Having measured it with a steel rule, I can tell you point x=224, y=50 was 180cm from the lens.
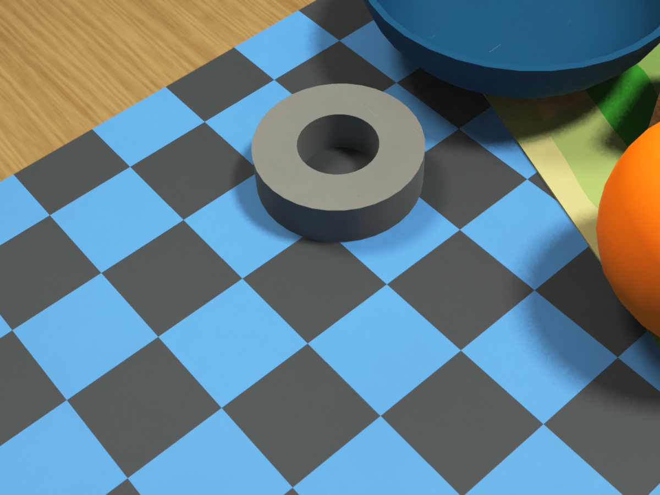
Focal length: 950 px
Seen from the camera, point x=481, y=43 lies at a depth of 42cm.
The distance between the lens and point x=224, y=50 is 180cm.
